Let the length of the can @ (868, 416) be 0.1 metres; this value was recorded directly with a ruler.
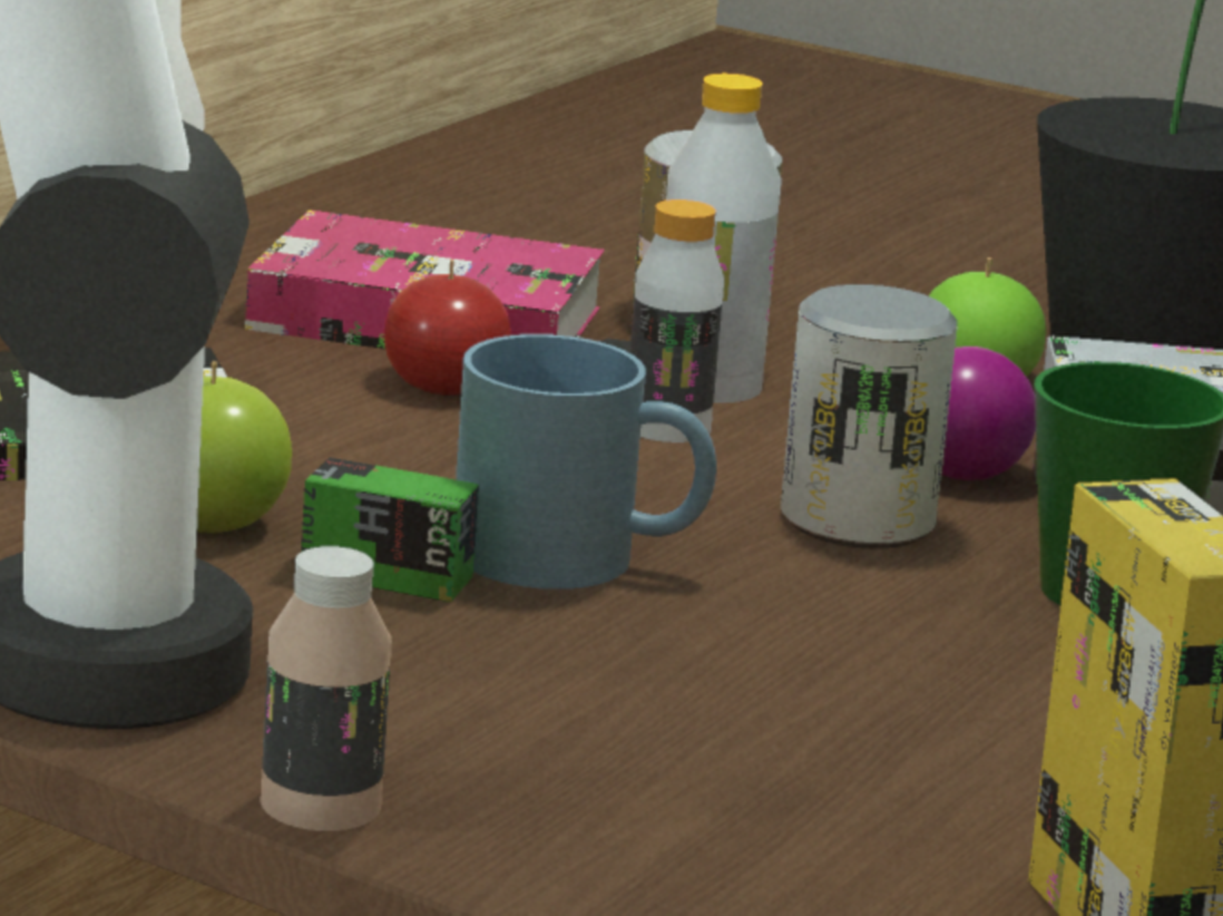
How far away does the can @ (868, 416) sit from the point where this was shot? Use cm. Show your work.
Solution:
Actual size ≈ 10.0 cm (as stated)
Edges: (855, 547), (881, 287)
Size in the image = √((881 − 855)² + (547 − 287)²) = 261 px
Focal length ≈ 3620 px
Distance = focal length × actual size ÷ size in the image = 3620 × 10.0 ÷ 261 = 138.7 cm
